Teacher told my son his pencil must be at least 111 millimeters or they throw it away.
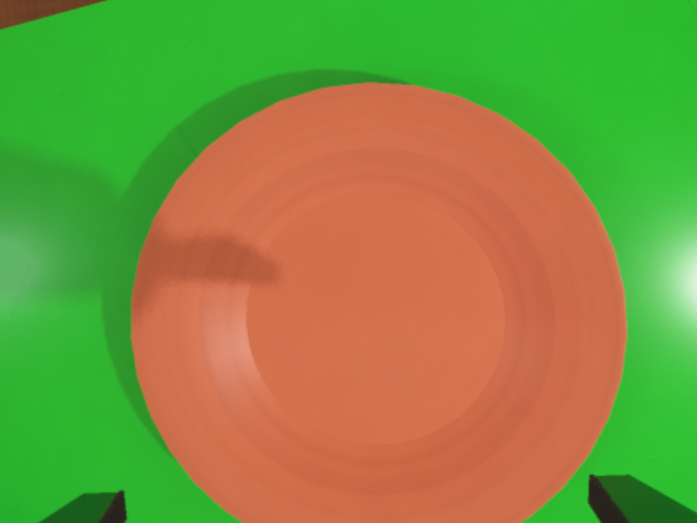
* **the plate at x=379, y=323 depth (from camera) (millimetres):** 227
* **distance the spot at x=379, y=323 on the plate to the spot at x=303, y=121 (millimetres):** 81
